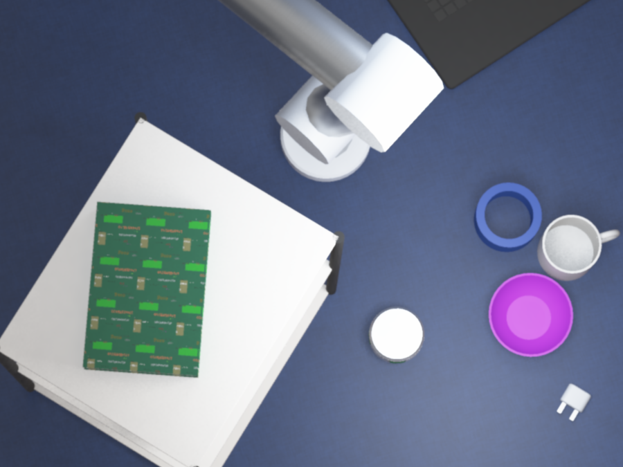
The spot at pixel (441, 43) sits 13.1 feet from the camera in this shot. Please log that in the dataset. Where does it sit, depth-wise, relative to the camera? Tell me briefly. The camera sees the spot at pixel (441, 43) at a depth of 13.1 feet.
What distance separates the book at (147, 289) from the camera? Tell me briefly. In camera coordinates, the book at (147, 289) has a depth of 11.2 feet.
